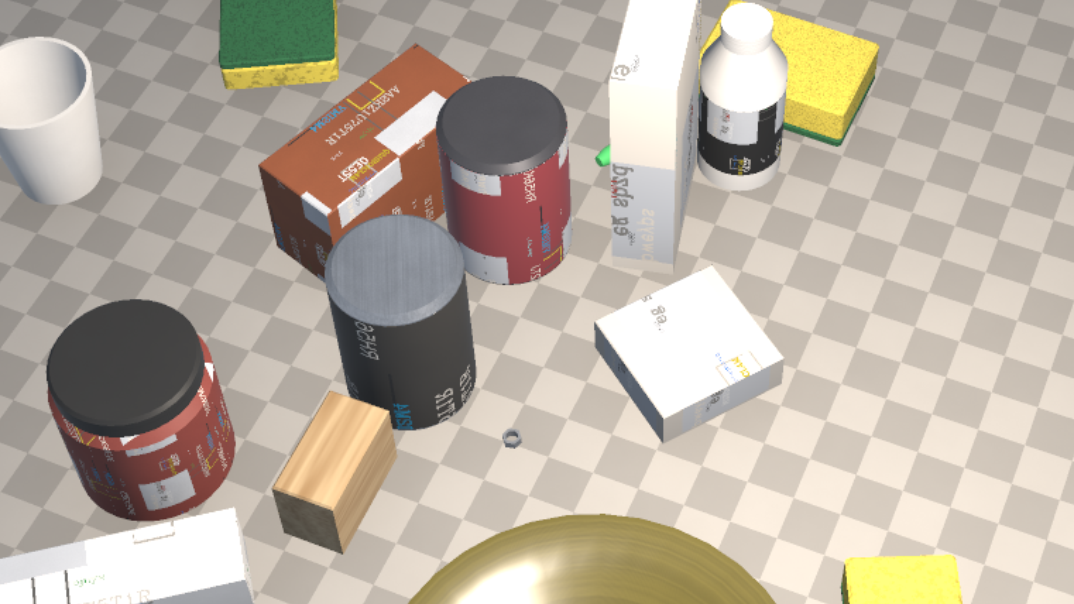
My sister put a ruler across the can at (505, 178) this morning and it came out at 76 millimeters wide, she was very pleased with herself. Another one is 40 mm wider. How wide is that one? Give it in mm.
116 mm

